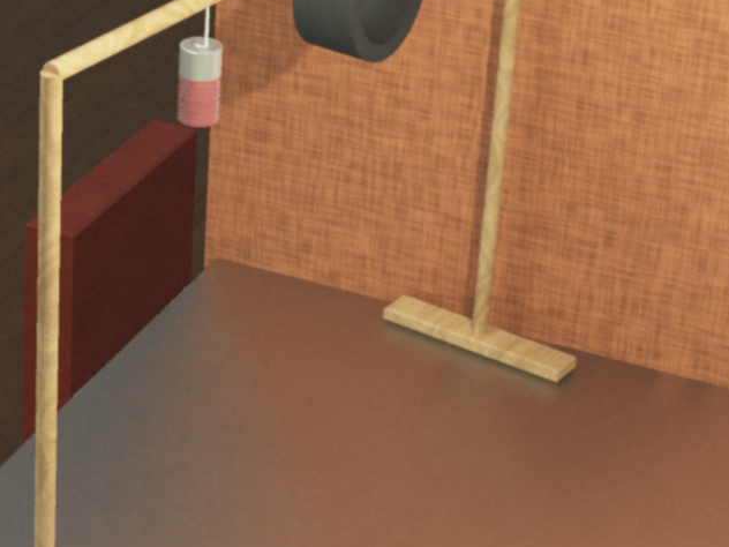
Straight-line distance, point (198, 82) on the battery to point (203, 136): 2.9 m.
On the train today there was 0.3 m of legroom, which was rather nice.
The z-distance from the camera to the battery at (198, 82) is 1.7 m.
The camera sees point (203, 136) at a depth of 4.6 m.
